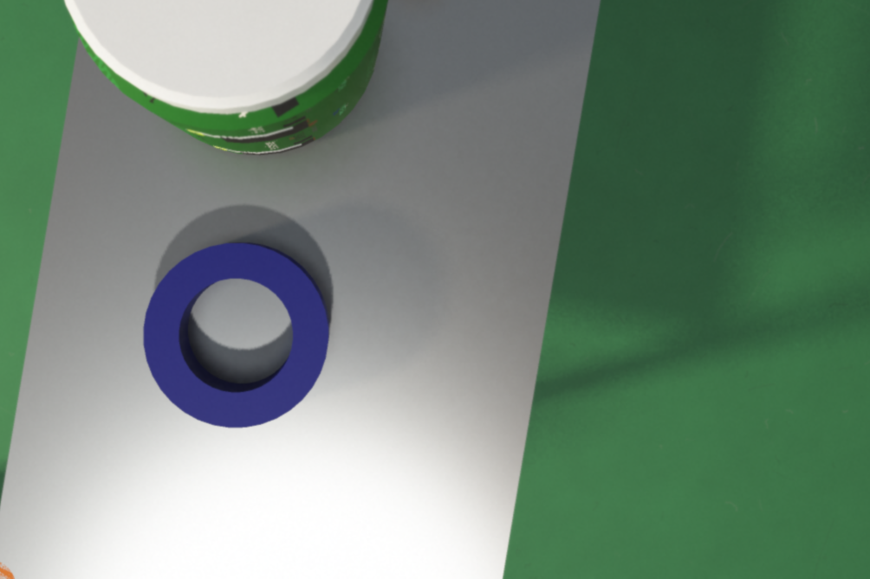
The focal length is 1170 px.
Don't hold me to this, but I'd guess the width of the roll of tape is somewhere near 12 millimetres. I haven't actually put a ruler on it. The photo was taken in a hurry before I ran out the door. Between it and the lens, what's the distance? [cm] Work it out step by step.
Physical span ≈ 5.2 cm
Opposite edges: (143, 334), (328, 334)
Span in the image = 328 - 143 = 185 px
Depth = focal length * physical span / span in the image = 1170 * 5.2 / 185 = 32.9 cm
